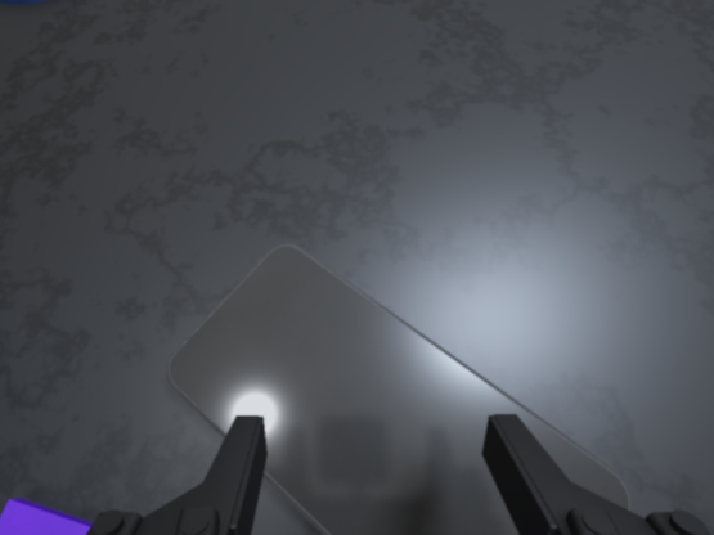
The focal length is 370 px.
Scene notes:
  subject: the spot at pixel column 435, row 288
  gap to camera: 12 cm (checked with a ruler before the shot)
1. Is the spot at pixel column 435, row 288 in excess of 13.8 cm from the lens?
no
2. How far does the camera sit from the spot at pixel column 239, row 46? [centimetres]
approximately 16.9 cm
